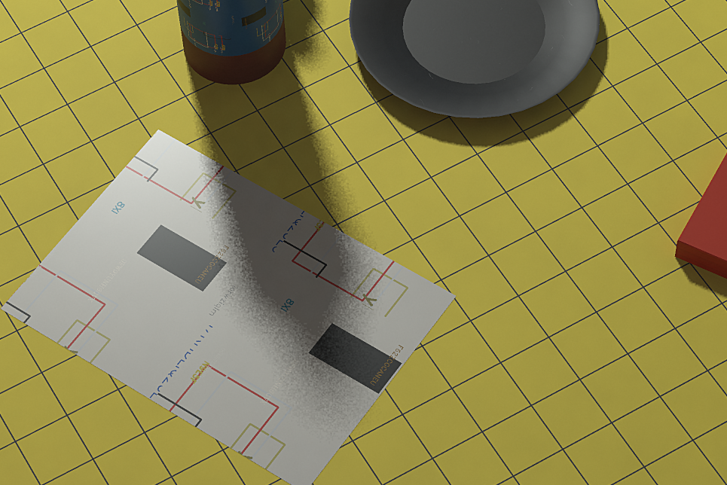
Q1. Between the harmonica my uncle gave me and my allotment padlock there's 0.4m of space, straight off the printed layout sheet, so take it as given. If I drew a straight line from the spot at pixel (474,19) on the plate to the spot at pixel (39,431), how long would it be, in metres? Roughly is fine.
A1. 0.5m

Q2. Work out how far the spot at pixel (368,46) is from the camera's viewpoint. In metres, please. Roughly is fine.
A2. 2.1m

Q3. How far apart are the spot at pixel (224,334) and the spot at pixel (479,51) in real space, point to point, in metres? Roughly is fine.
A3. 0.3m

